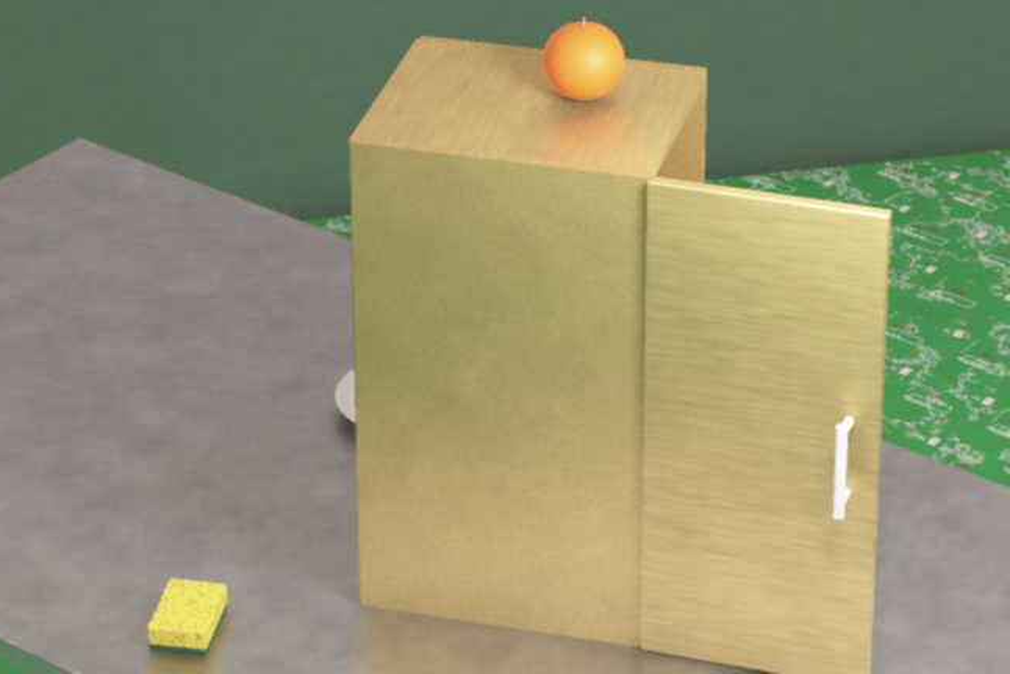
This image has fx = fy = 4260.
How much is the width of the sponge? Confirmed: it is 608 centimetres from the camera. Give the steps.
Depth ≈ 608.0 cm (as stated)
Opposite edges: (155, 613), (220, 620)
Span in the image = sqrt((220 - 155)^2 + (620 - 613)^2) = 65 px
Physical span = depth * span in the image / focal length = 608.0 * 65 / 4260 = 9.3 cm
